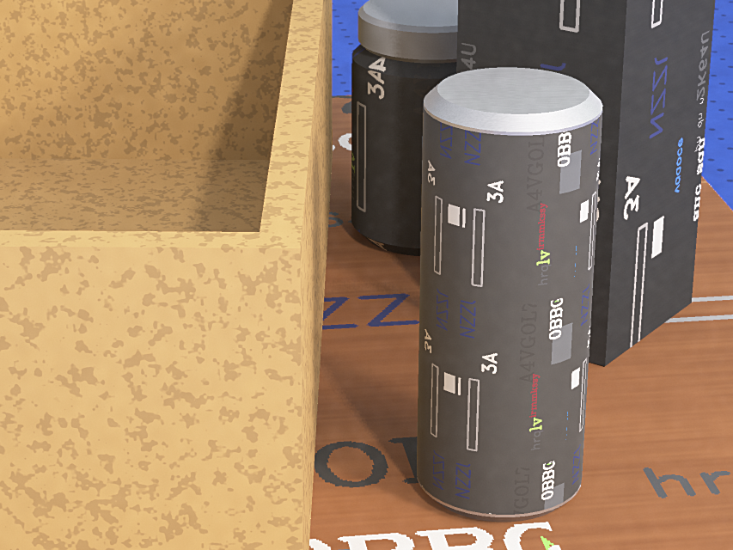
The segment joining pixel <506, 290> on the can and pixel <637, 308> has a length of 16cm.
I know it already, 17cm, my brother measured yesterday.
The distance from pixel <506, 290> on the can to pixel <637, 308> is 17cm.
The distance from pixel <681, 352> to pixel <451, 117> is 21cm.
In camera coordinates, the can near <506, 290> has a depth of 61cm.
